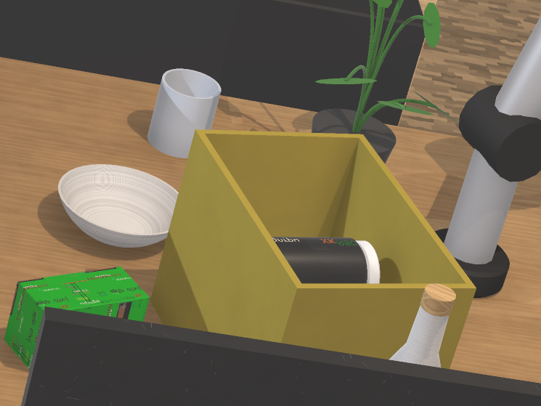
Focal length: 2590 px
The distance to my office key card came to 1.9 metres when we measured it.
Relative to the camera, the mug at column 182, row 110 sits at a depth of 3.12 metres.
